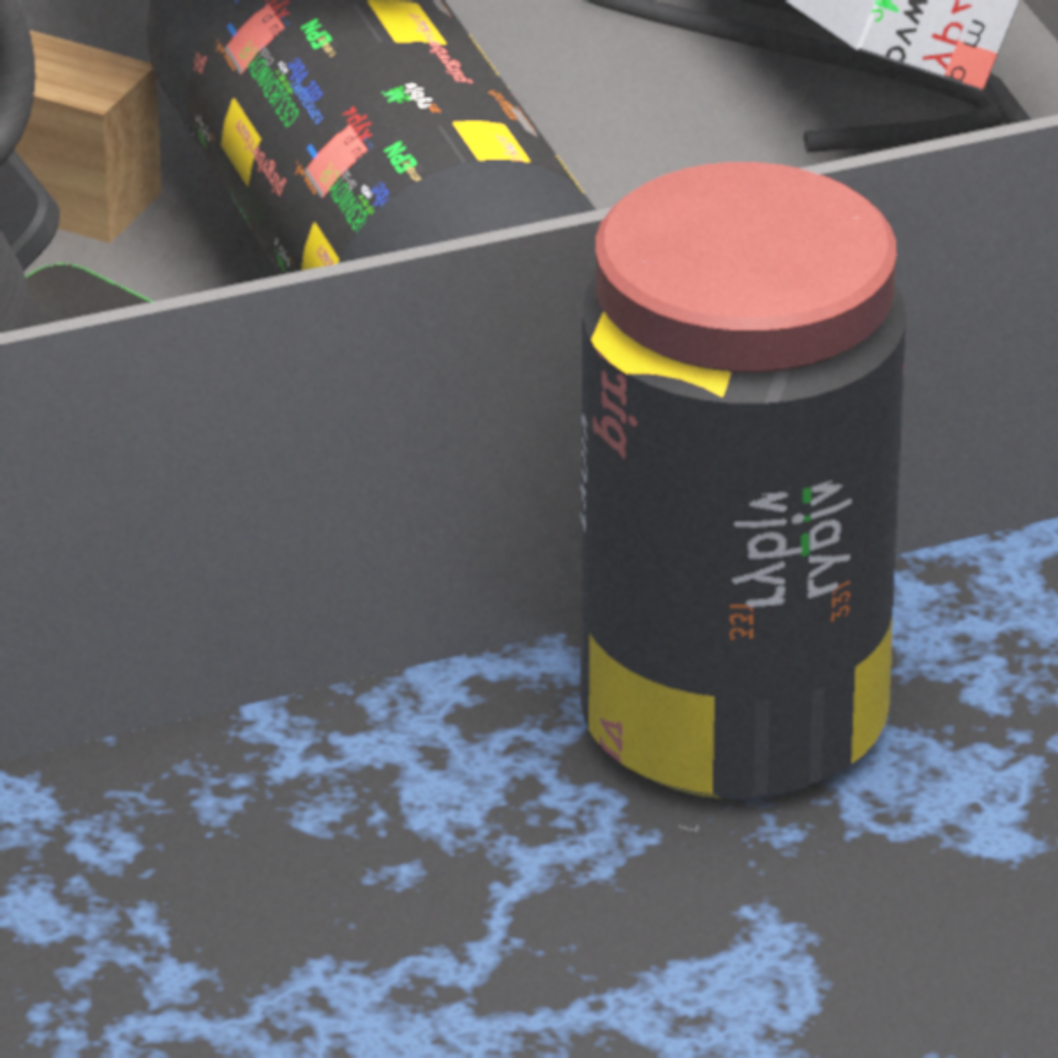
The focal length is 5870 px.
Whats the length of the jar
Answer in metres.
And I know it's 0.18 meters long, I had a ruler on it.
0.18
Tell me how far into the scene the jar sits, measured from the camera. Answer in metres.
1.6
